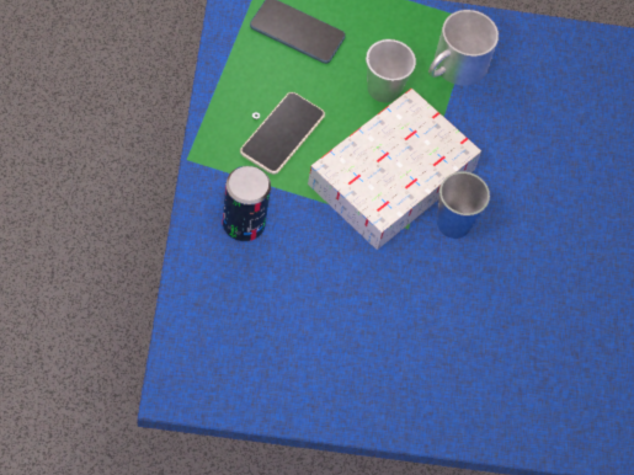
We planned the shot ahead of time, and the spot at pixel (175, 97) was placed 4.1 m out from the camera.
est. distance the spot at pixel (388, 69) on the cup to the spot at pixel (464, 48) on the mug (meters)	0.2
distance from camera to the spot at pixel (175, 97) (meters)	4.1
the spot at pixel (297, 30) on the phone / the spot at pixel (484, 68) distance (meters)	0.4
